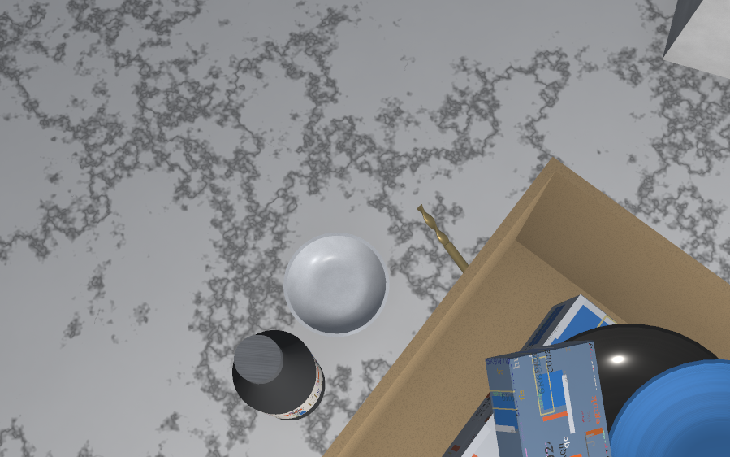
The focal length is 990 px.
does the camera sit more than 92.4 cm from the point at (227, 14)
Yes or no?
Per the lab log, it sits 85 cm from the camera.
no
